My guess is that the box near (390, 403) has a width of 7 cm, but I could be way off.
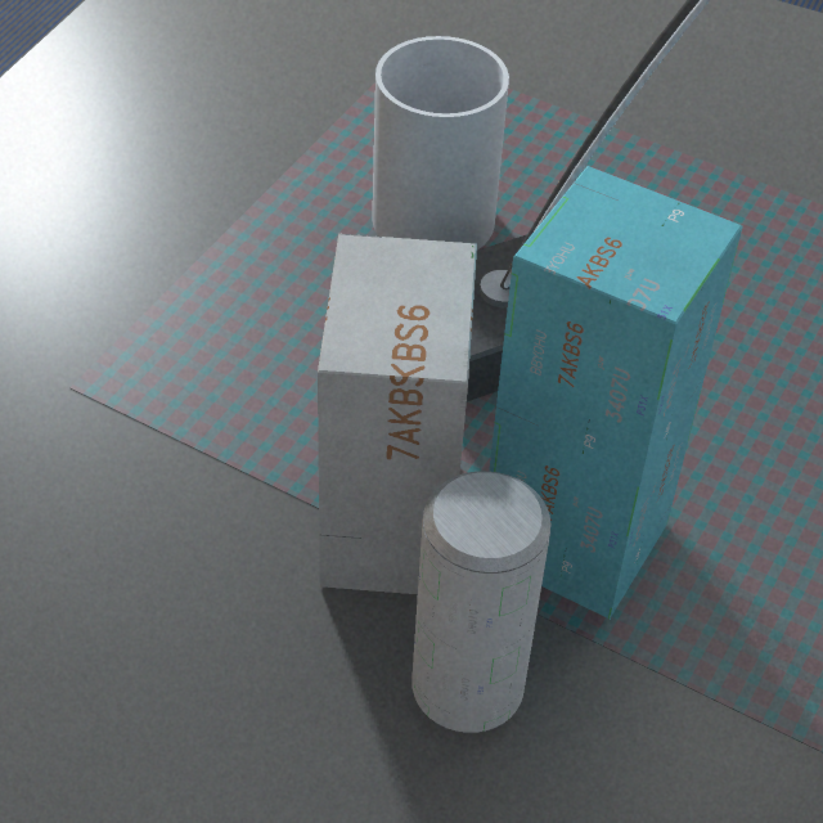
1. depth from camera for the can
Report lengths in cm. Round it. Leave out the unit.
66
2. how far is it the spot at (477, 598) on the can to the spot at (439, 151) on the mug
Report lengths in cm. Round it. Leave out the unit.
32
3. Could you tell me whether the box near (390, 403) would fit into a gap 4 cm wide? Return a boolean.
False
